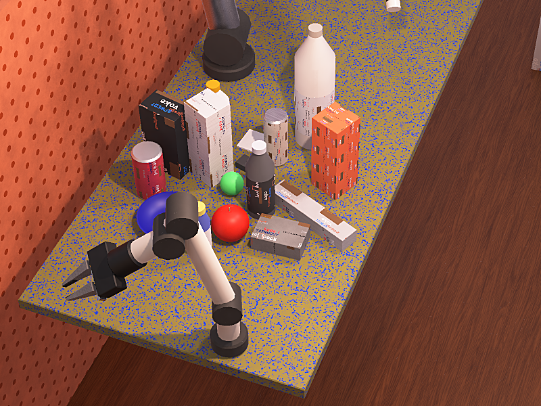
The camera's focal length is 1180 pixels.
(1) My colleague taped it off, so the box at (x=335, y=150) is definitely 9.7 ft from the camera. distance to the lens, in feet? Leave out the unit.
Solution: 9.7
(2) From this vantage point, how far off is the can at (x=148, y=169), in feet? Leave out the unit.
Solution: 9.9
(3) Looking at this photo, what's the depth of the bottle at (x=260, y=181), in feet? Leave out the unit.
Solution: 9.6
